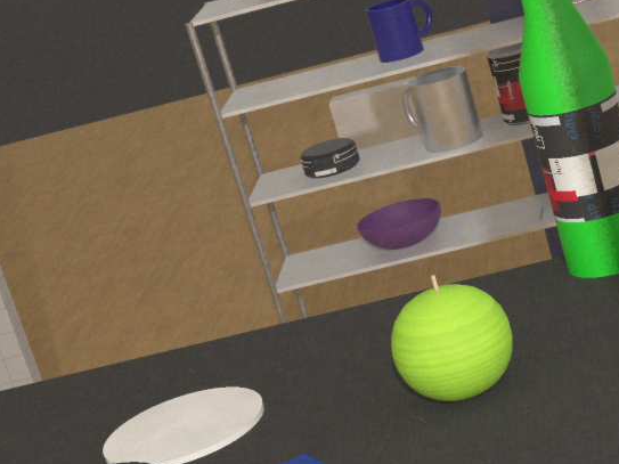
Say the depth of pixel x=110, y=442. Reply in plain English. Close to 1098 mm.
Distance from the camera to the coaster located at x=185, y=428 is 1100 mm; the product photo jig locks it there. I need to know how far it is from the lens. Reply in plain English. It's 1100 mm away.
